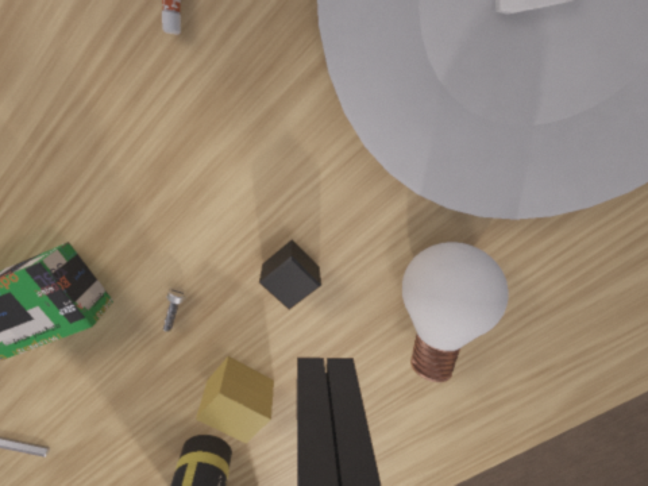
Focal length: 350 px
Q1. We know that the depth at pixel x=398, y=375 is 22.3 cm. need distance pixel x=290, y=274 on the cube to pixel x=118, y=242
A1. 9.3 cm.

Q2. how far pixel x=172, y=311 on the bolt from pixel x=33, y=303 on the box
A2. 6.4 cm.

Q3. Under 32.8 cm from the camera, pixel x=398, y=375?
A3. Yes.

